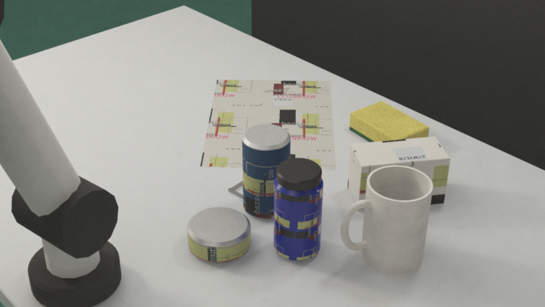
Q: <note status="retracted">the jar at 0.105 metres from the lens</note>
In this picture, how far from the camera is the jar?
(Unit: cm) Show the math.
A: True size ≈ 6.0 cm
Edge pixels: (274, 209), (321, 209)
Size in the image = 321 − 274 = 47 px
Focal length ≈ 800 px
Distance from the camera = focal length × true size / size in the image = 800 × 6.0 / 47 = 102.1 cm
